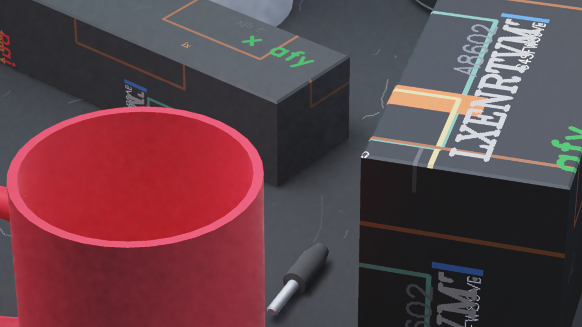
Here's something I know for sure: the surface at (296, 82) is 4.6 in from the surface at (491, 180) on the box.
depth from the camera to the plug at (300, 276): 24.5 in
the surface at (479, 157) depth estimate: 22.4 in
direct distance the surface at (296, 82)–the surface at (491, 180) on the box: 4.6 in
